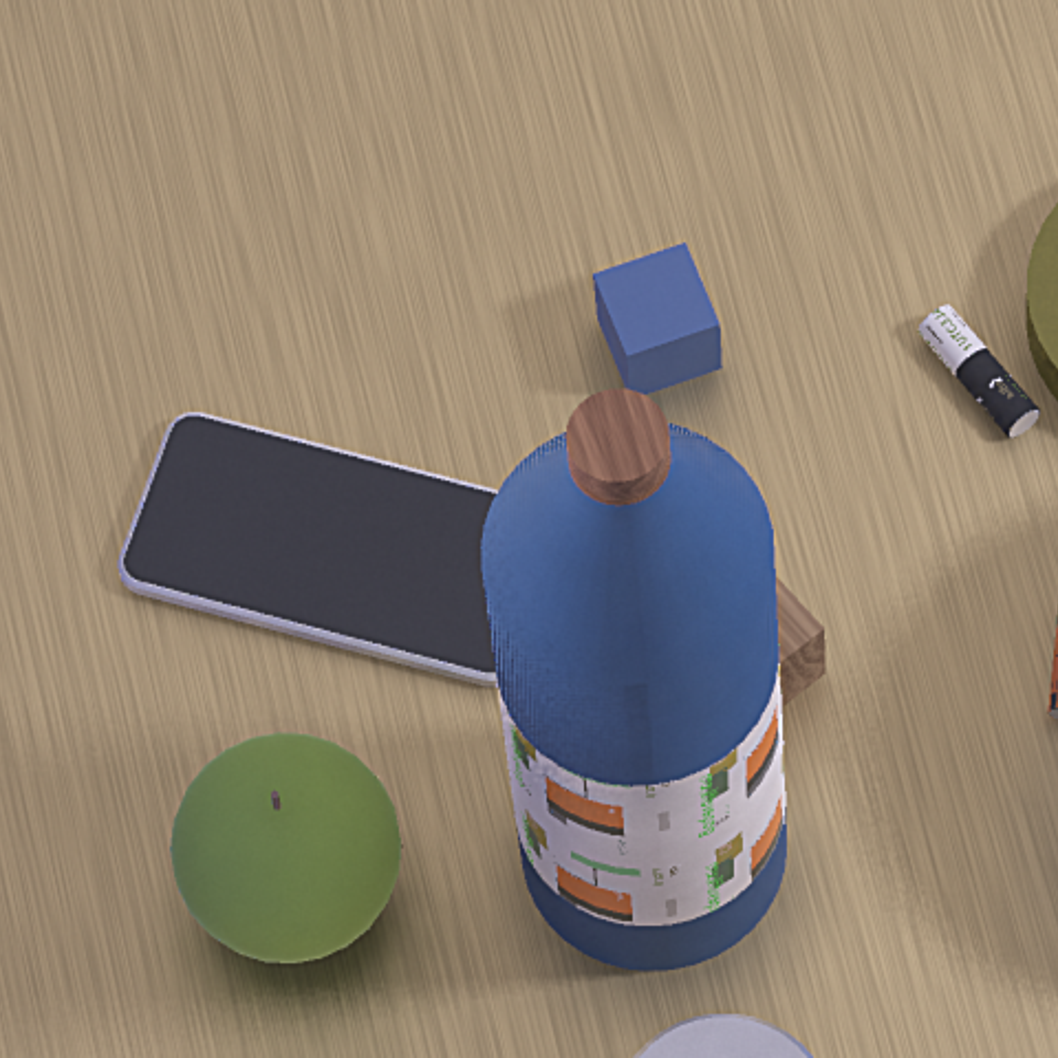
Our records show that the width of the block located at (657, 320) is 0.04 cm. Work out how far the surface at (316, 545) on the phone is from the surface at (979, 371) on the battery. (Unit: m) Around 0.23 metres.
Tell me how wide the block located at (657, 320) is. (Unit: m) 0.04 cm can't be right. It looks like about 0.04 metres.
